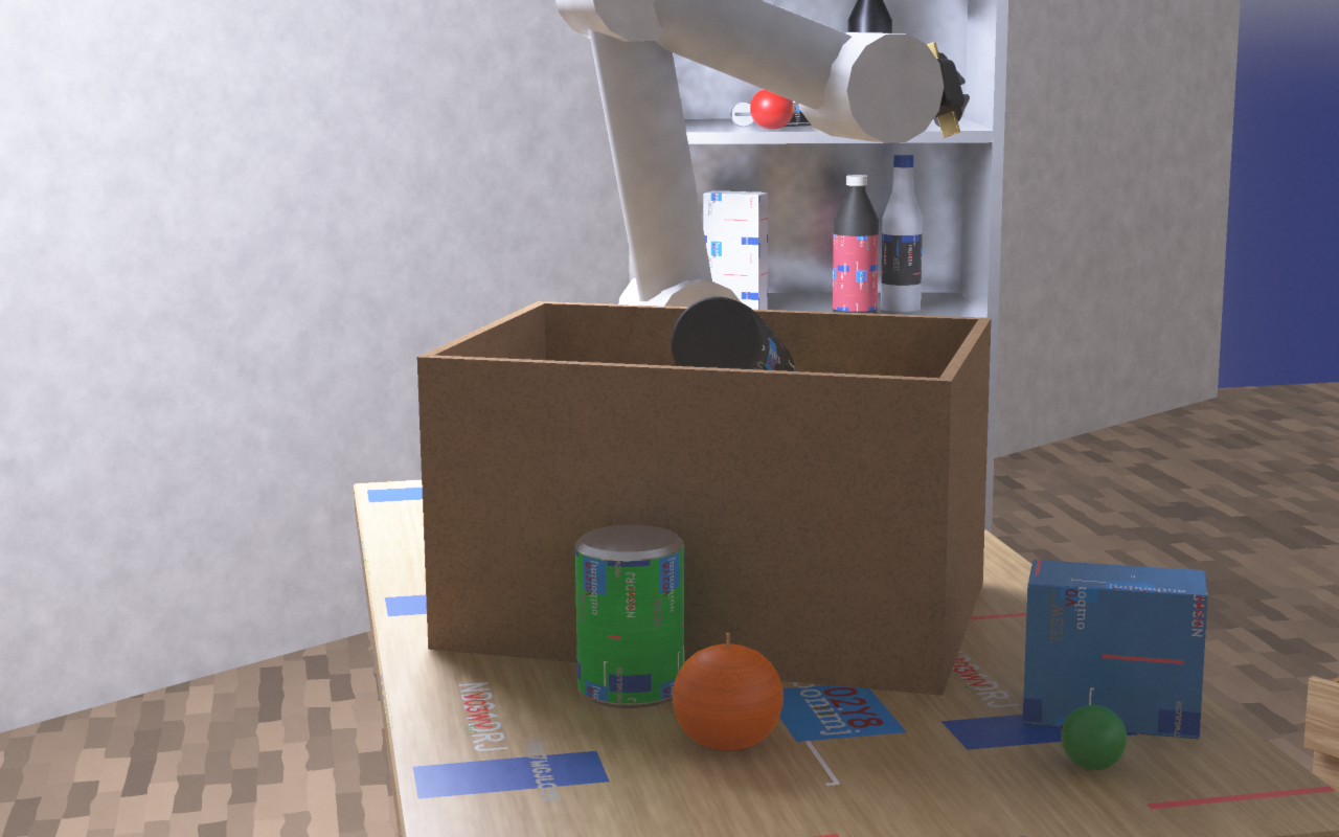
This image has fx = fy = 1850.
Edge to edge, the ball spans 39 millimetres.
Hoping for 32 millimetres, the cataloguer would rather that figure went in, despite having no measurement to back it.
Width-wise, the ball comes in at 39 millimetres.
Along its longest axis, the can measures 123 millimetres.
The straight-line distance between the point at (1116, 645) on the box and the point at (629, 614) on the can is 318 millimetres.
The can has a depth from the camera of 1230 millimetres.
